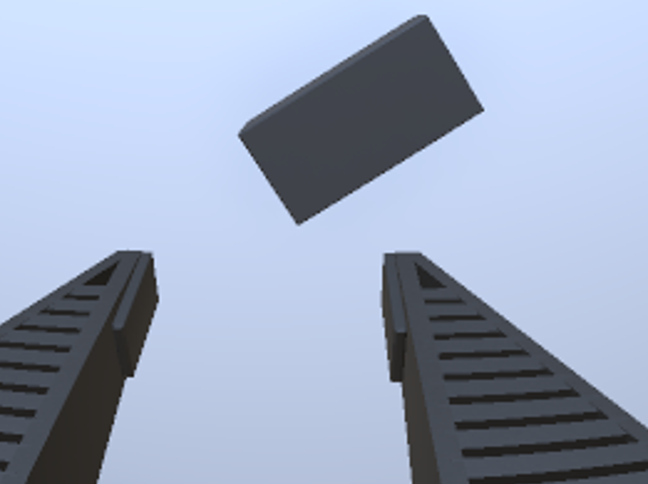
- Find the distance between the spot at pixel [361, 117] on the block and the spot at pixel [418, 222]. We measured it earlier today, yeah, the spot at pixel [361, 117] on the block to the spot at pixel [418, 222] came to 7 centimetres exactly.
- 7 centimetres
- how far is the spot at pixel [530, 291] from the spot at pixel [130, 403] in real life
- 20.3 centimetres
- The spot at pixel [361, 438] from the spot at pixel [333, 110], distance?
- 17.3 centimetres
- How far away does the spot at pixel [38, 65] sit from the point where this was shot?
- 29.8 centimetres
